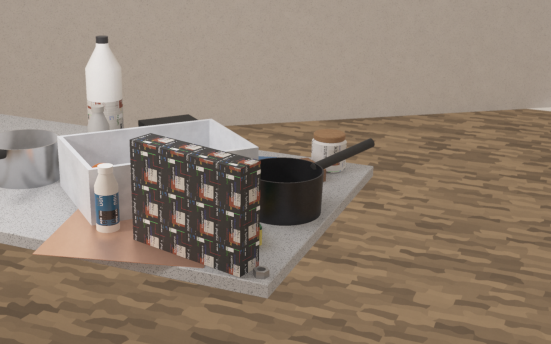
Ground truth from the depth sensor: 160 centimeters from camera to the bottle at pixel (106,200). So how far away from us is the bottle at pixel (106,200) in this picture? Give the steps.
Distance from the camera = 160.0 cm (from the question)
No estimate is needed, so the answer is 160.0 cm.
